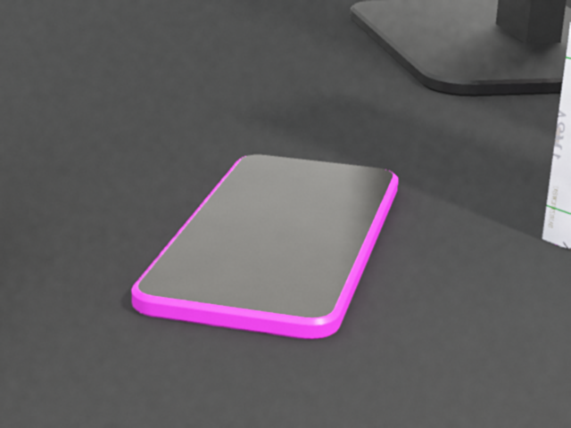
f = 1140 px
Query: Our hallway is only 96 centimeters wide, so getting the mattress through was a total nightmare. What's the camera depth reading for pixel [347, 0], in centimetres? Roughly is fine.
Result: 91
